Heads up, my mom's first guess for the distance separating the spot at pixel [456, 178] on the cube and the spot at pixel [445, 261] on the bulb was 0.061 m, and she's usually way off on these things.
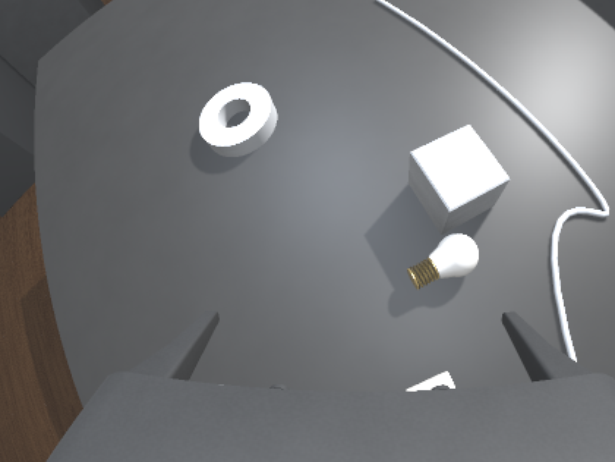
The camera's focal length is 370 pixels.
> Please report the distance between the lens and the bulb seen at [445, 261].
around 0.23 m
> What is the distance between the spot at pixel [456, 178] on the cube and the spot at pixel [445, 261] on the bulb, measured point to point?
around 0.055 m
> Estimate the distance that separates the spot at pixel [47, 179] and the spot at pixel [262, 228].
around 0.313 m
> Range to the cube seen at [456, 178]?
around 0.223 m
